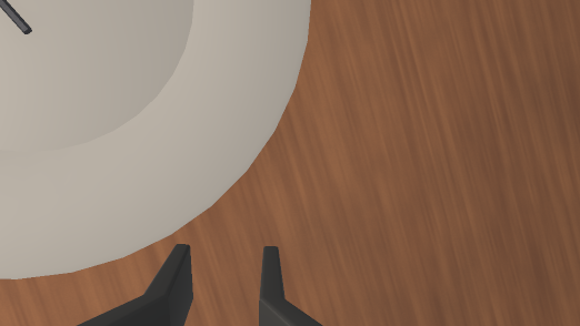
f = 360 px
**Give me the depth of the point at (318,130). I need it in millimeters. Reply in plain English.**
Around 191 millimetres.

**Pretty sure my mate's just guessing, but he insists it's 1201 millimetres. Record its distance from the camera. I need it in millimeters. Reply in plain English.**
Estimated at 191 millimetres.

